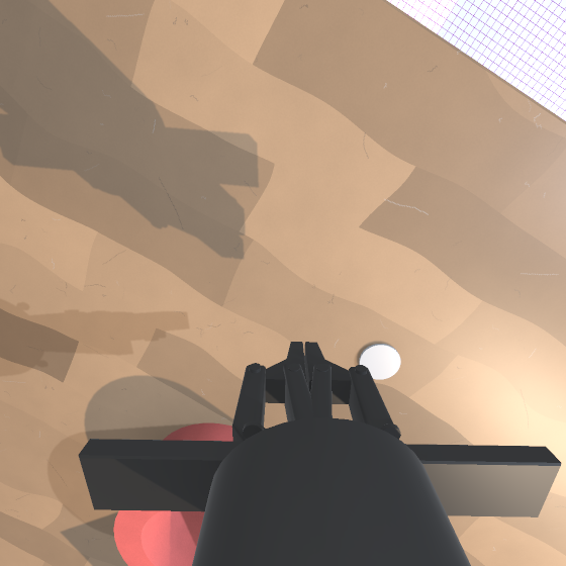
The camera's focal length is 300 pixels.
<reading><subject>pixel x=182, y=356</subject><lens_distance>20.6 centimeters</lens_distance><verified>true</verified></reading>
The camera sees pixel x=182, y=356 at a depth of 20.6 centimeters.
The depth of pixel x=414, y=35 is 14 centimeters.
